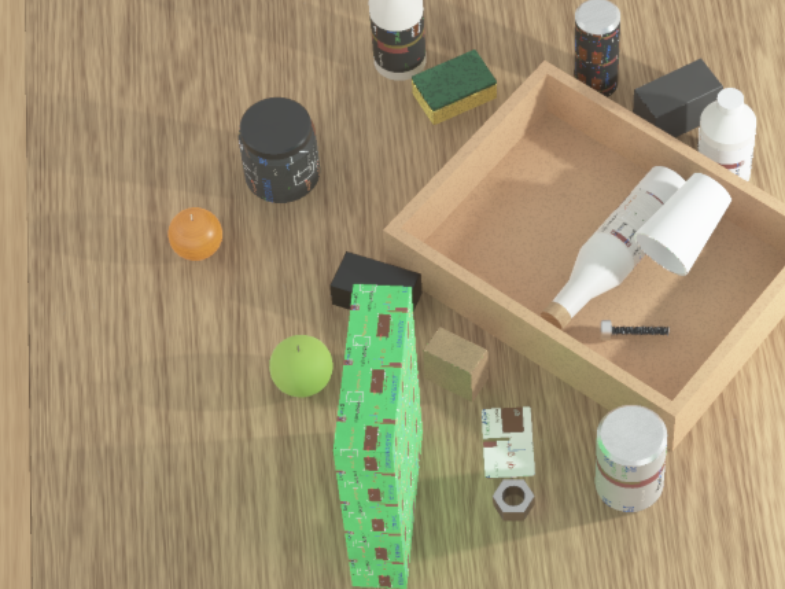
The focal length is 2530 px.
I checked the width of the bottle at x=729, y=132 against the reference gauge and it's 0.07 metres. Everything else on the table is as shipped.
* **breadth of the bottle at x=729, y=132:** 0.07 metres
